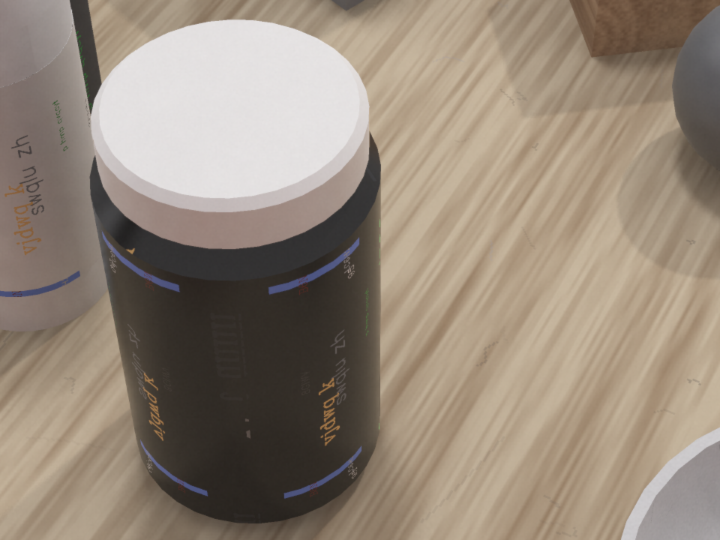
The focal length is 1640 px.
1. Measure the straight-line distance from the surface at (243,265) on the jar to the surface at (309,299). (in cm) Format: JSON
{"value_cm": 1.9}
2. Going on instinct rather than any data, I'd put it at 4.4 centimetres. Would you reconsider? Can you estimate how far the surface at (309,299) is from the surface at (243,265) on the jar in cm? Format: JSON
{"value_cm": 1.9}
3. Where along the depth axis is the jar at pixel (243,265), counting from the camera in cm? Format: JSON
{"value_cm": 34.1}
